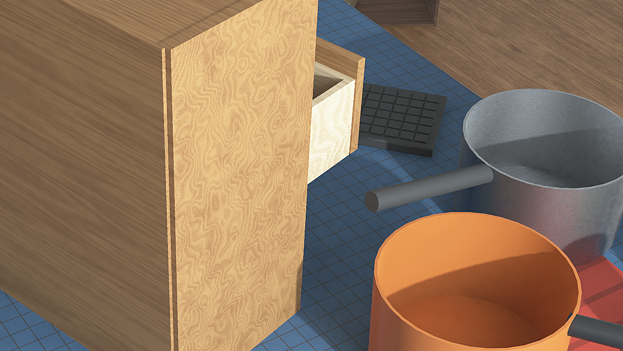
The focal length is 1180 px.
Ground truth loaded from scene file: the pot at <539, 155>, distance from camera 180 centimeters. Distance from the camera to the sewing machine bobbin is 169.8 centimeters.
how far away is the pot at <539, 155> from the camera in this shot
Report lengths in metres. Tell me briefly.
Based on your figure, 1.8 m.
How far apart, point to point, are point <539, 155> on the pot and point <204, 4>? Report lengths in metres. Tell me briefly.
0.781 m
